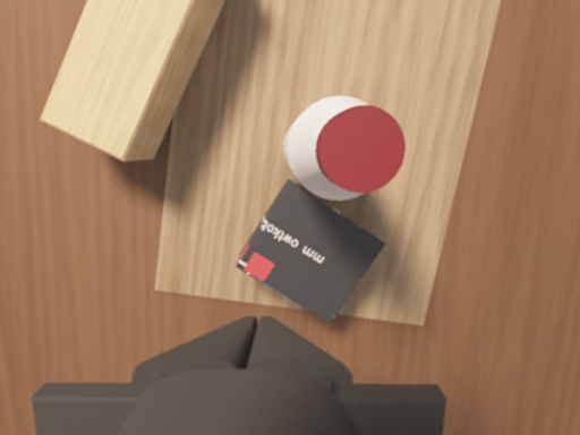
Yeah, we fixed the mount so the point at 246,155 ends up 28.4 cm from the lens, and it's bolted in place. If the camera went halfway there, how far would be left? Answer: 14.2 cm
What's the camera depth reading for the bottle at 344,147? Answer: 13.5 cm
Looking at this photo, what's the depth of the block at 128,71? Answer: 21.4 cm
